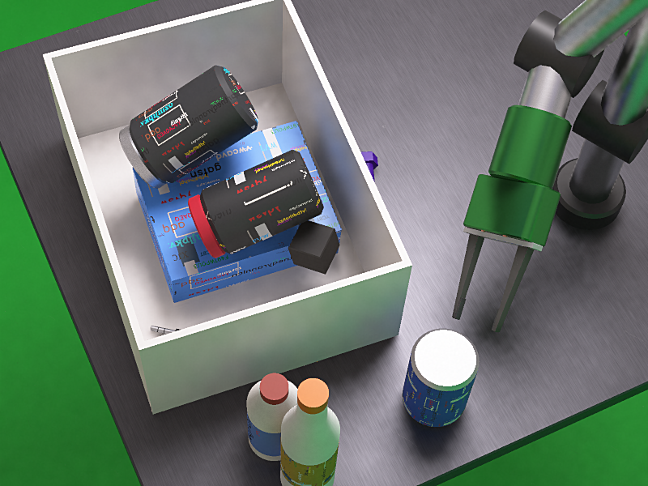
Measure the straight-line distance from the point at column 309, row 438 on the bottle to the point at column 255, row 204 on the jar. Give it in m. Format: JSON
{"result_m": 0.28}
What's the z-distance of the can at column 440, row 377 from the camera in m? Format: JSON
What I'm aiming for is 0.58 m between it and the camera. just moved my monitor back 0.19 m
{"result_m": 1.34}
